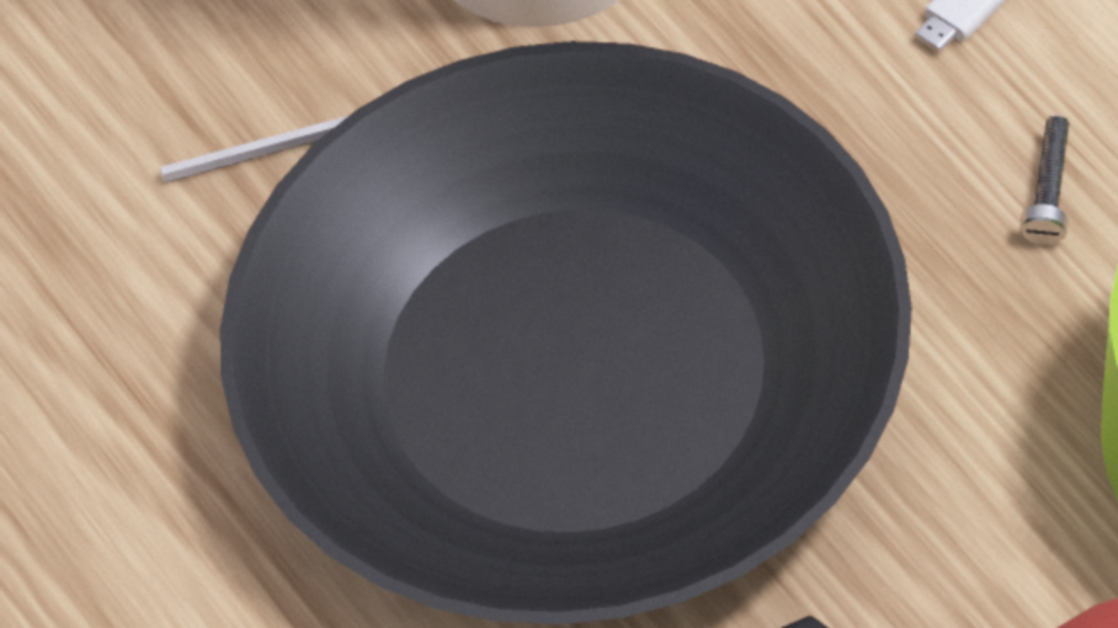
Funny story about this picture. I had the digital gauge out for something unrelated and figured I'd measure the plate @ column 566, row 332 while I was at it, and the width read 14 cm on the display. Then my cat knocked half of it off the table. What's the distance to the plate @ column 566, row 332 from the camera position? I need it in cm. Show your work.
Actual size: about 14.0 cm (your figure)
Edges: (231, 415), (901, 248)
Size in the image = sqrt((901 - 231)^2 + (415 - 248)^2) = 690 px
Focal length: about 3570 px
Depth = focal length * actual size / size in the image = 3570 * 14.0 / 690 = 72.4 cm
